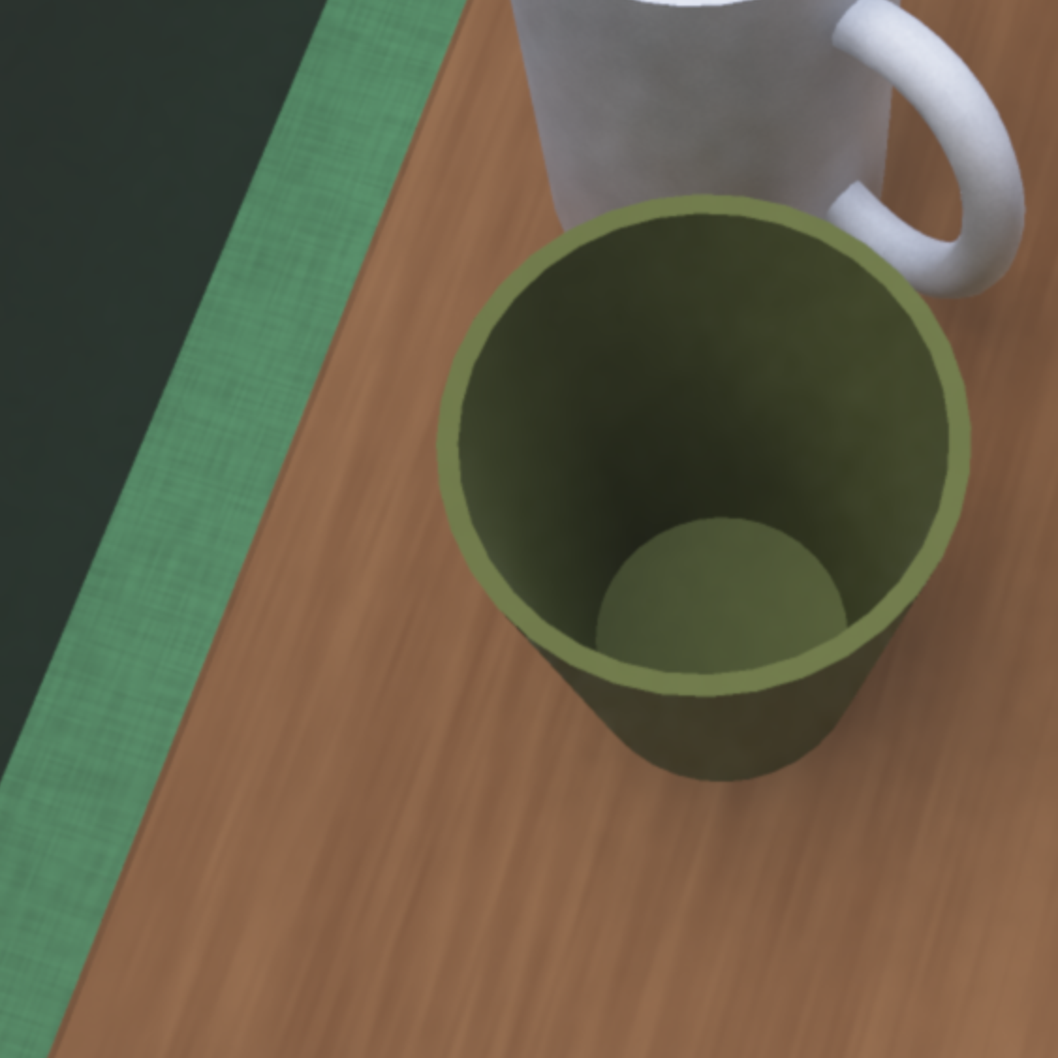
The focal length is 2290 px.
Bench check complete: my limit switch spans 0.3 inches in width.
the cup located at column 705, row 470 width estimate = 3 inches.
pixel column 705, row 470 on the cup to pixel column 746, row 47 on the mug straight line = 3.4 inches.
